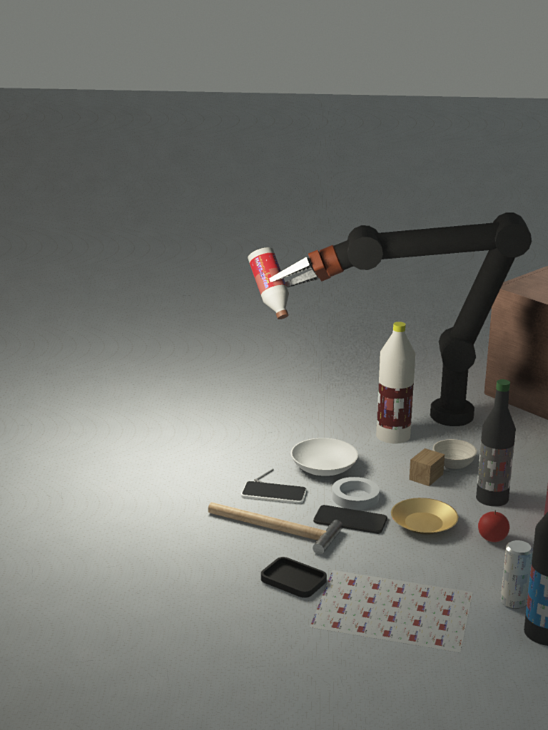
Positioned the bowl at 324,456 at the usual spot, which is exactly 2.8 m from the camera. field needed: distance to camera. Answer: 2.8 m
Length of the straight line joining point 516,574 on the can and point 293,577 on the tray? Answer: 0.42 m
